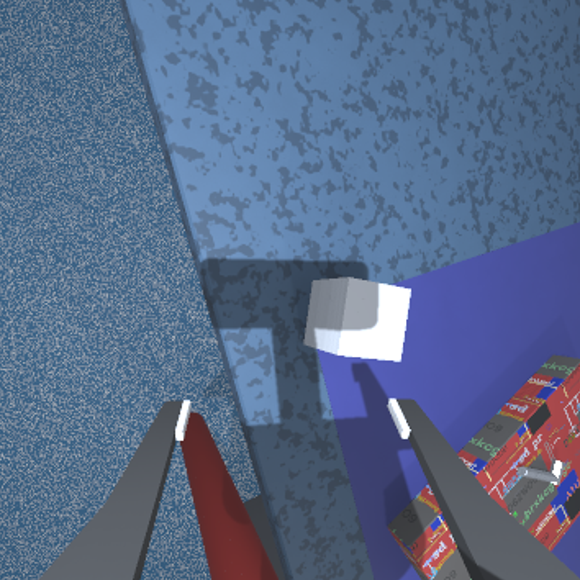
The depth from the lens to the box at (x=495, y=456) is 288 millimetres.
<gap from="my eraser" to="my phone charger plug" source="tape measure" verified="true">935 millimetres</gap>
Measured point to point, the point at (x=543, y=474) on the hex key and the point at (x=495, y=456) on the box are 55 millimetres apart.
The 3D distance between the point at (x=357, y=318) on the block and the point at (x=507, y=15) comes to 319 millimetres.
